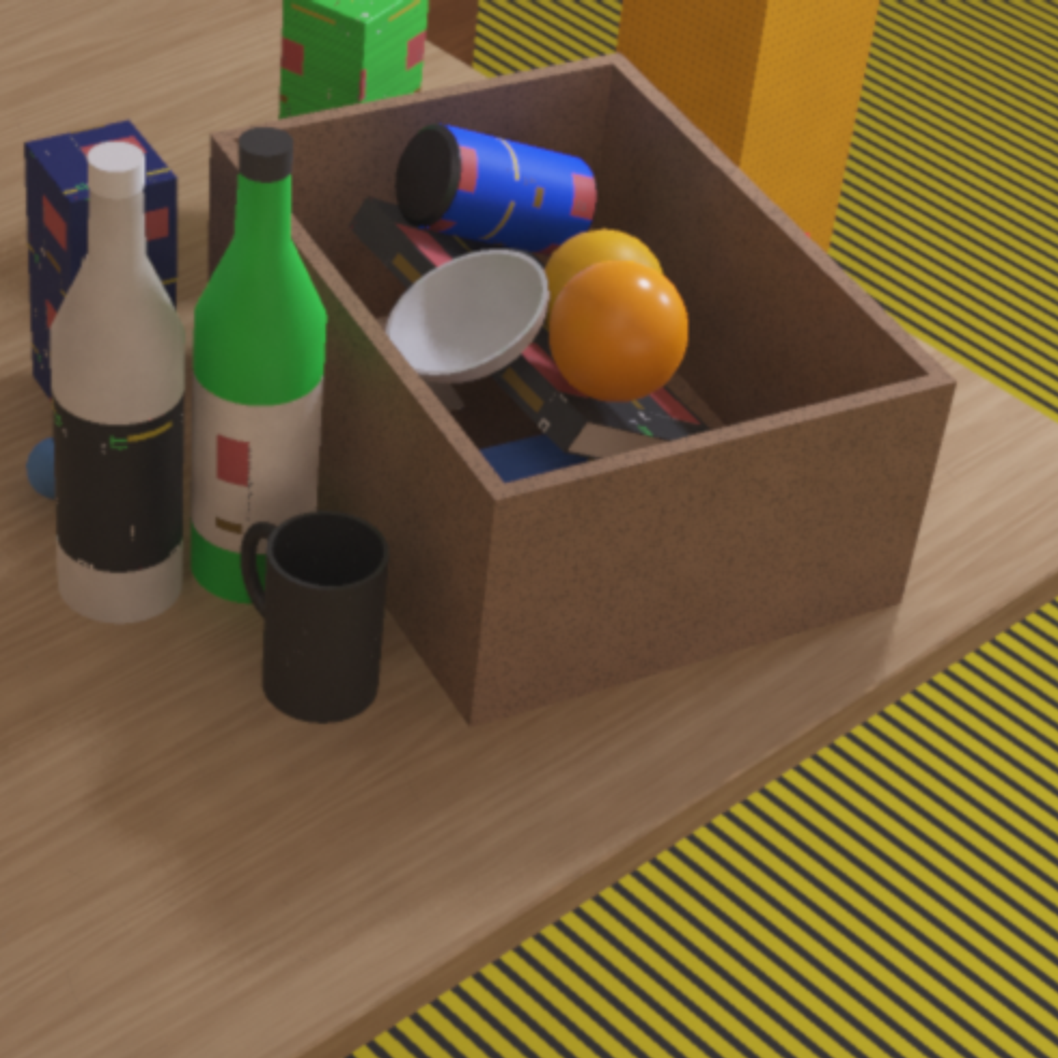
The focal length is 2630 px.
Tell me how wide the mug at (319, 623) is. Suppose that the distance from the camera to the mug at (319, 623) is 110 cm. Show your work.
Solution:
Distance ≈ 110.0 cm (as stated)
Edges: (263, 617), (382, 617)
Apparent span = 382 − 263 = 119 px
Physical span = distance × apparent span ÷ focal length = 110.0 × 119 ÷ 2630 = 5.0 cm
